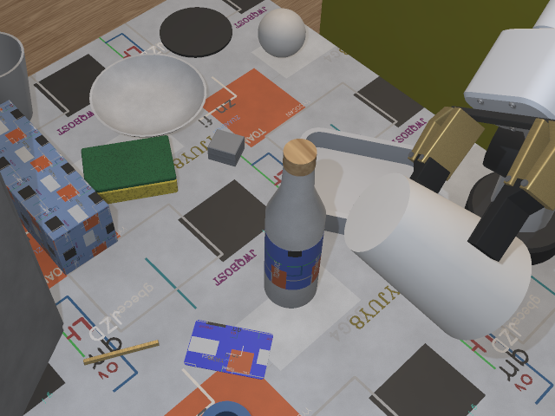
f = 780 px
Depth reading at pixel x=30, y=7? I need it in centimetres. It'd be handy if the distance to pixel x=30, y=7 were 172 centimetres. The depth at pixel x=30, y=7 is 235 centimetres.
